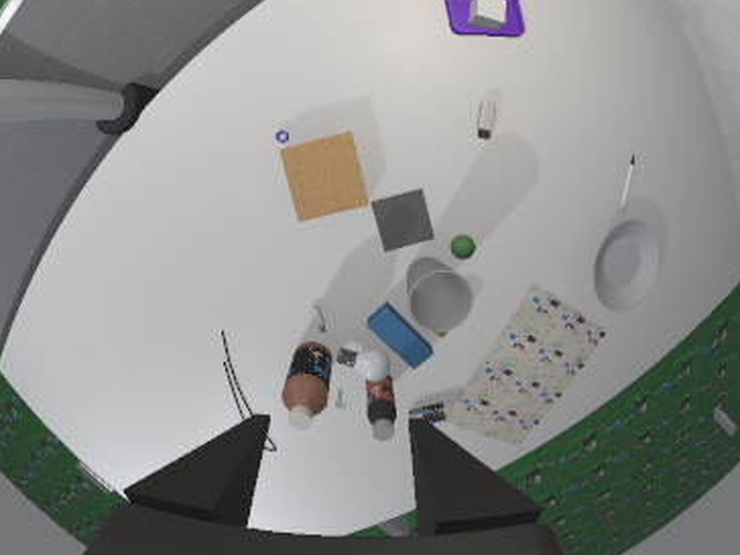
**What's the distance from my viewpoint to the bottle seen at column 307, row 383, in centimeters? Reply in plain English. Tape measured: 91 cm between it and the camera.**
That's given as 91 cm.

